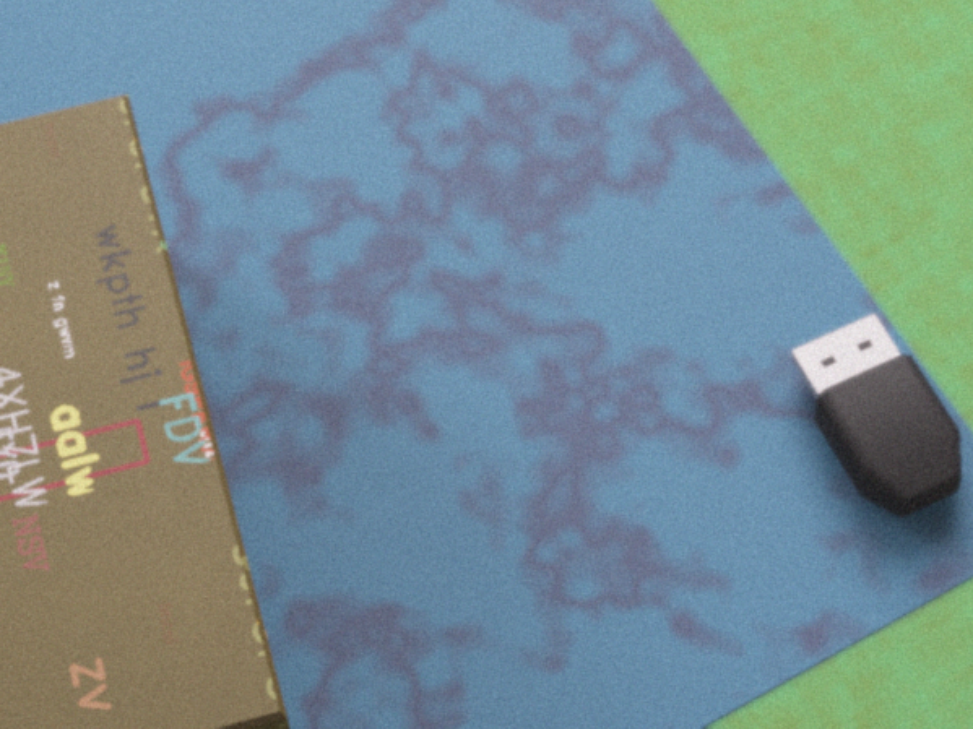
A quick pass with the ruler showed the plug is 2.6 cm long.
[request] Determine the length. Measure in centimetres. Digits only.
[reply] 2.6
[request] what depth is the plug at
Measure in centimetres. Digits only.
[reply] 39.1
